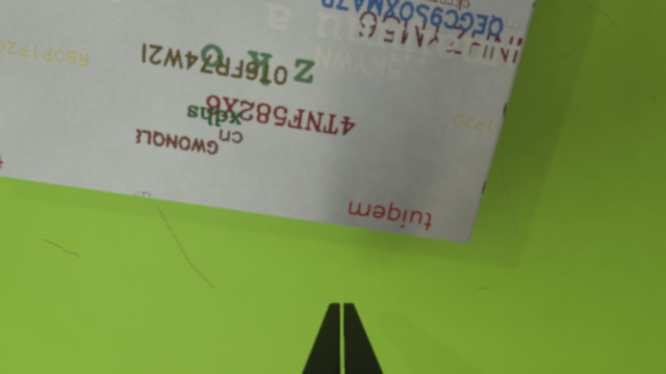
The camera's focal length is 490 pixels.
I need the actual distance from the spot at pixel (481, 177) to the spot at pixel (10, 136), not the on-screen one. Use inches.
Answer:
4.3
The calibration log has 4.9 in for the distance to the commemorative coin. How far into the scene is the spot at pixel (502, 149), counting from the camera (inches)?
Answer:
5.8
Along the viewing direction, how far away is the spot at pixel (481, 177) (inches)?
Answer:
4.5
